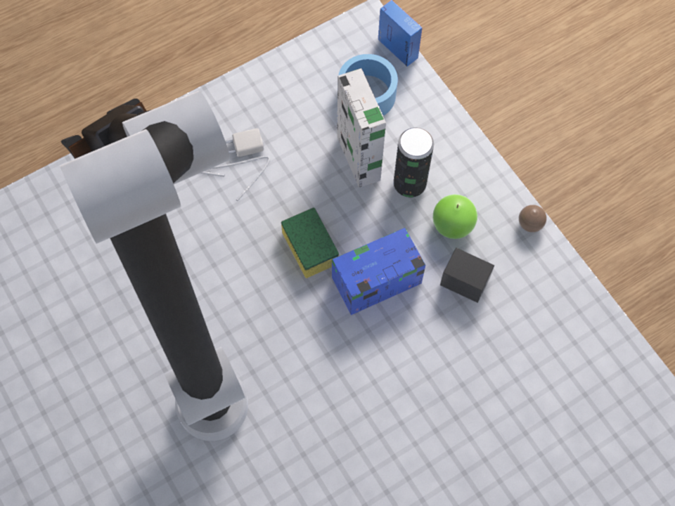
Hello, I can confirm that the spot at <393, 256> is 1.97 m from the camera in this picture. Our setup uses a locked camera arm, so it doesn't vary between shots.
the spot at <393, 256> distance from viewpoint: 1.97 m.
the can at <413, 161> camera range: 1.98 m.
